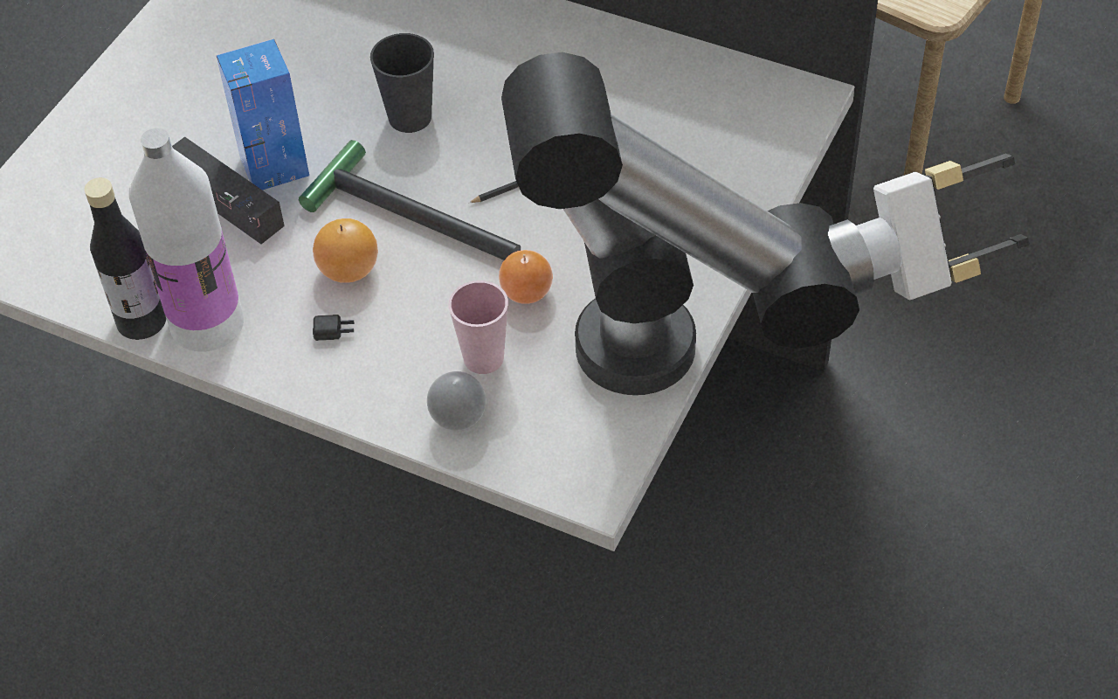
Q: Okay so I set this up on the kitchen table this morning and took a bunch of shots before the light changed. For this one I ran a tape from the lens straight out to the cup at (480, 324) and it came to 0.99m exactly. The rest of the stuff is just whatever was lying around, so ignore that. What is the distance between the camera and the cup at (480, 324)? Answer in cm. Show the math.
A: Distance from the camera = 99.0 cm, as given
Answer: 99.0 cm
